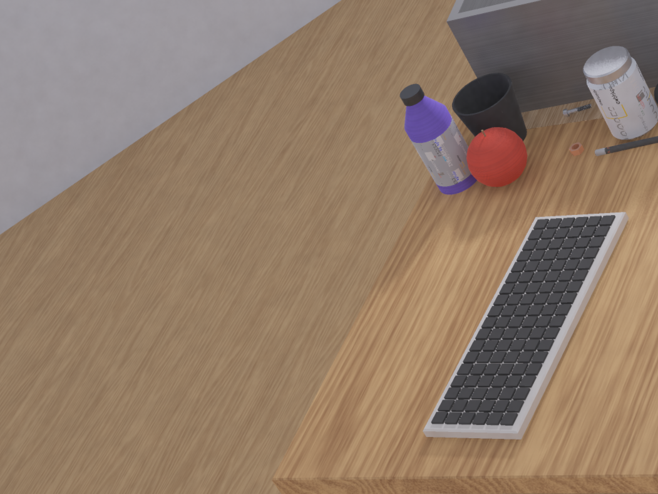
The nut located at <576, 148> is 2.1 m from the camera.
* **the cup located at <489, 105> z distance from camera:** 2.2 m
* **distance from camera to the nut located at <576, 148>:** 2.1 m
